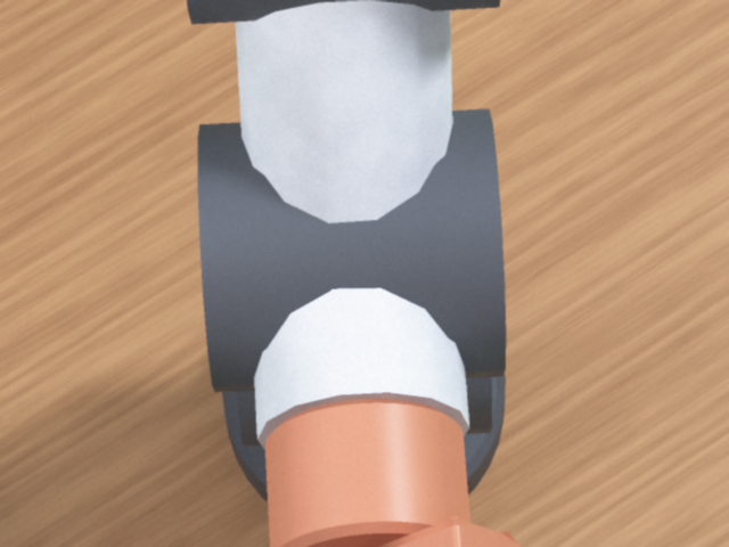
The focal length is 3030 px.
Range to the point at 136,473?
53.2 inches
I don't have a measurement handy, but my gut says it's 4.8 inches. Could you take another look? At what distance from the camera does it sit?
53.2 inches
